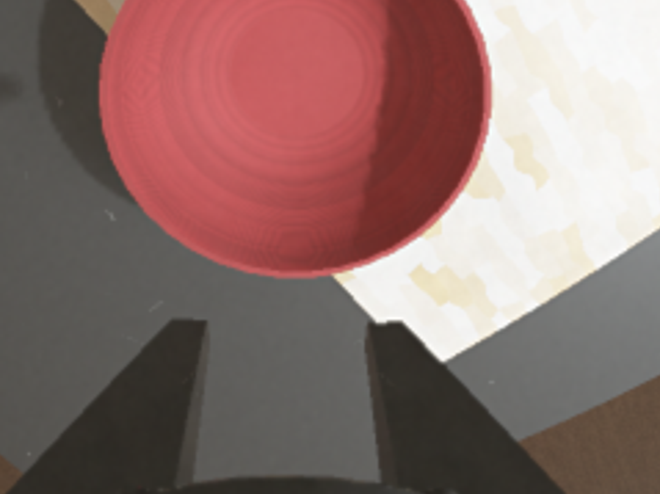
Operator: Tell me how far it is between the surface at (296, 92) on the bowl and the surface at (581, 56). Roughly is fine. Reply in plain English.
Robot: 5 in
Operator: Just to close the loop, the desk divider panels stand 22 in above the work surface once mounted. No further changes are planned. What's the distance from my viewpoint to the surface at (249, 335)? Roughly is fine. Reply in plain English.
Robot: Its depth is about 13 in.
